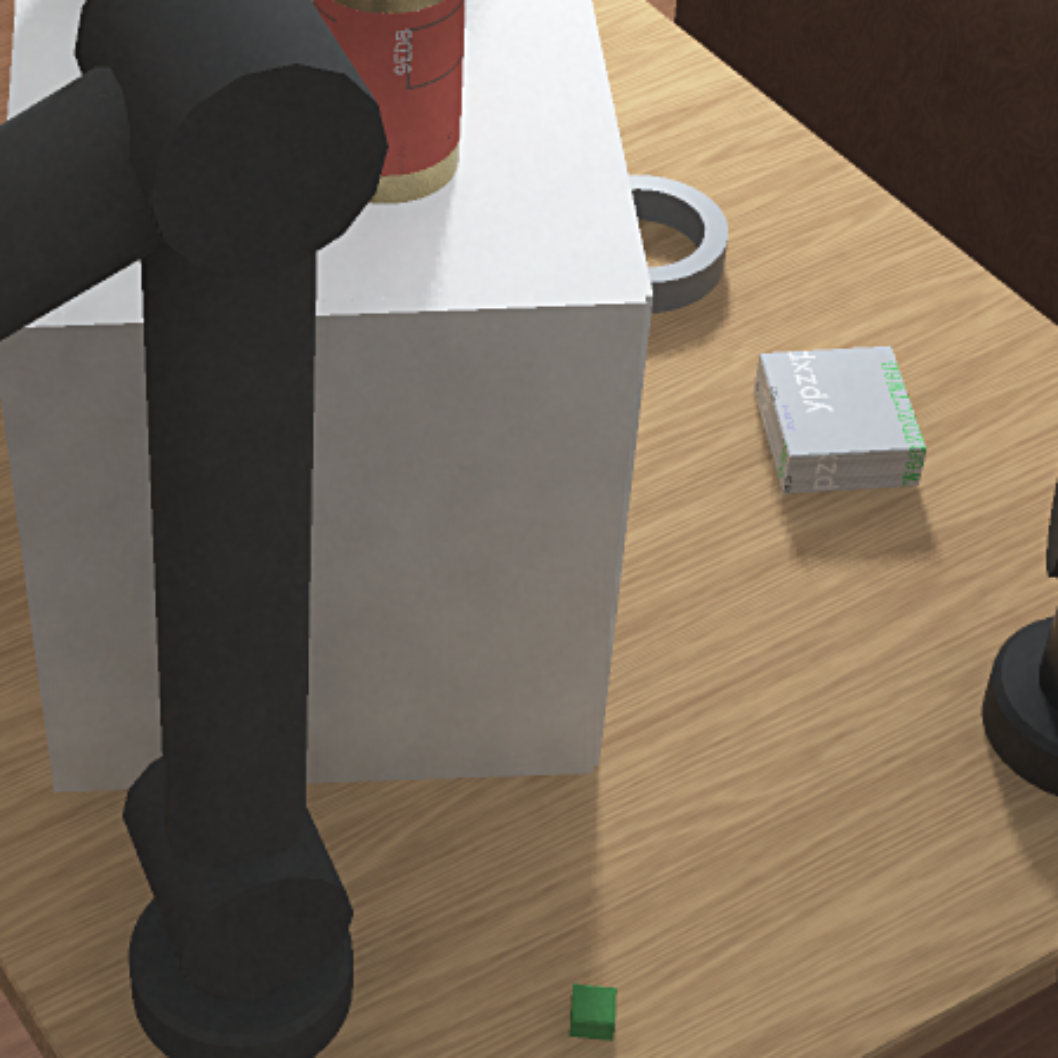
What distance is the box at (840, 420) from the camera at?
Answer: 138.5 centimeters
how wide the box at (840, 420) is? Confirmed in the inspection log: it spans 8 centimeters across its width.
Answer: 8 centimeters
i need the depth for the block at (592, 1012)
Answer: 114 centimeters
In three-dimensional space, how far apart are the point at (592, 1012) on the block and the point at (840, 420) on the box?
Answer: 41.2 centimeters
